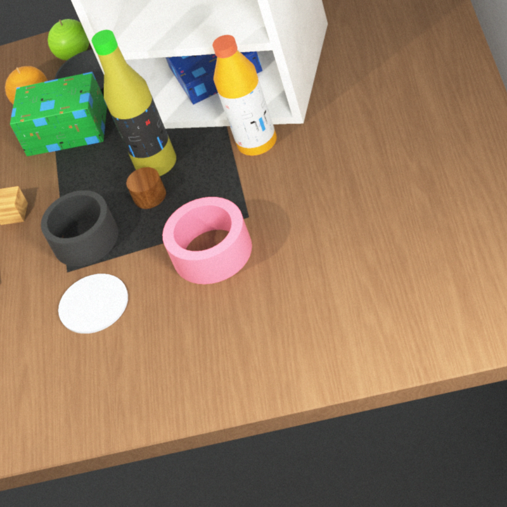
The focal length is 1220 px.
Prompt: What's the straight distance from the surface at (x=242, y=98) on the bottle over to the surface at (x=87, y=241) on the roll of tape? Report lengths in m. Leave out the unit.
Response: 0.27

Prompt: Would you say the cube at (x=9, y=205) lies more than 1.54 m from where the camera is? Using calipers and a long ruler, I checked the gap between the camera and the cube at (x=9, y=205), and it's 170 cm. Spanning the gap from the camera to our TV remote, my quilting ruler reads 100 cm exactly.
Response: yep

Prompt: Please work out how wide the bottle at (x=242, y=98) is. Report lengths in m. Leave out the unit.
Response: 0.05

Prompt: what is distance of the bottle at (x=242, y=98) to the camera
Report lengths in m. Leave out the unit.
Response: 1.59

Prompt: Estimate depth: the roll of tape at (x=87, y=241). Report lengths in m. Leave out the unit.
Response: 1.6

